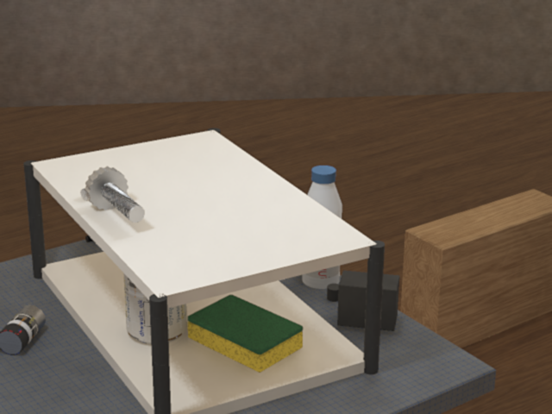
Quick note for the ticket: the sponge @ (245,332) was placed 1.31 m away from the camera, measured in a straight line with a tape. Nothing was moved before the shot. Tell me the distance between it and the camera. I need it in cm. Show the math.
Depth = 131.0 cm (from the question)
Answer: 131.0 cm
